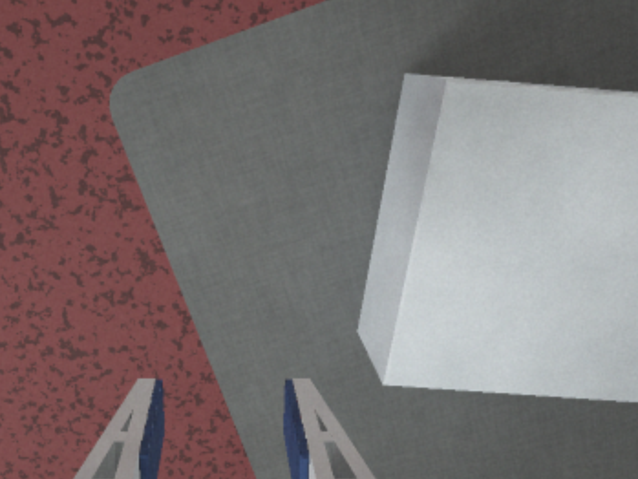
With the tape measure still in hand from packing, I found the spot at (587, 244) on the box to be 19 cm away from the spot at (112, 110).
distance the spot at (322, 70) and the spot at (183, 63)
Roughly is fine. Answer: 6 cm
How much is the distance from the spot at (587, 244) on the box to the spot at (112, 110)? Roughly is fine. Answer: 19 cm
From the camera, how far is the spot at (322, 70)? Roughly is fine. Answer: 23 cm
